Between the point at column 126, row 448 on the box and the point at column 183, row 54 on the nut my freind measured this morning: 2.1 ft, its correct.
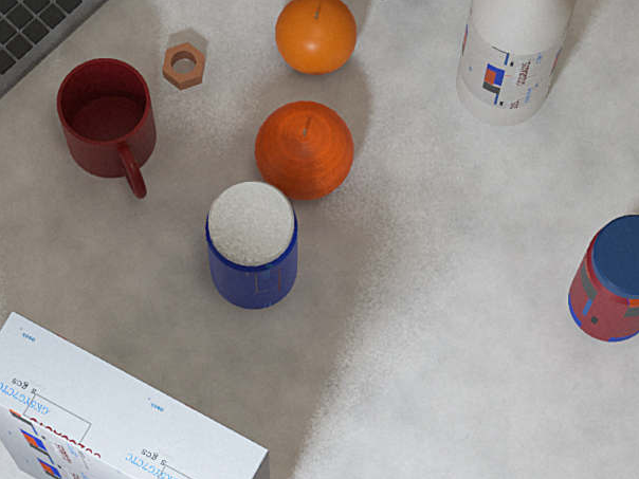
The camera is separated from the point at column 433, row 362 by 7.2 ft.
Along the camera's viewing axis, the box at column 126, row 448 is 5.8 ft out.
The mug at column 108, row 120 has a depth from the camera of 7.4 ft.
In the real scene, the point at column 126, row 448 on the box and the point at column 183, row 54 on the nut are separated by 2.1 ft, point to point.
